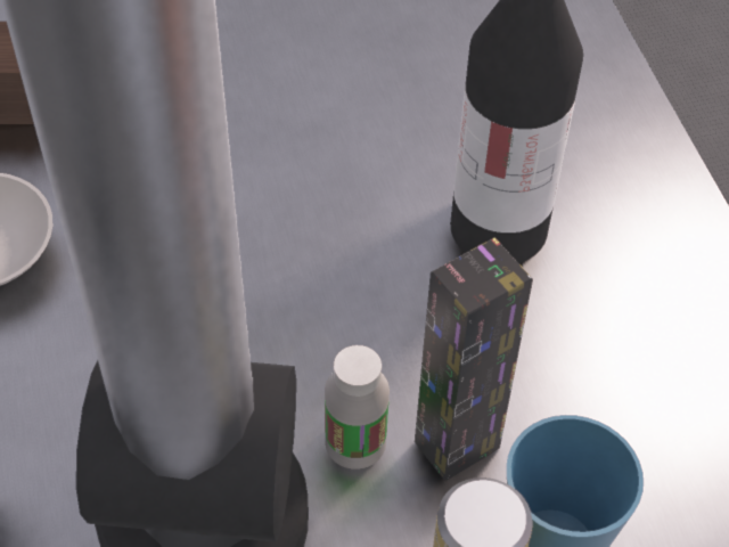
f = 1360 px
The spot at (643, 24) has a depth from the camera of 2.536 m.
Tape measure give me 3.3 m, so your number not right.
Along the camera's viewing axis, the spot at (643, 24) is 3.3 m out.
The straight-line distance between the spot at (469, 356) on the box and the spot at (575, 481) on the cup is 0.175 m.
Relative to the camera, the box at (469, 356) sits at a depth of 1.041 m.
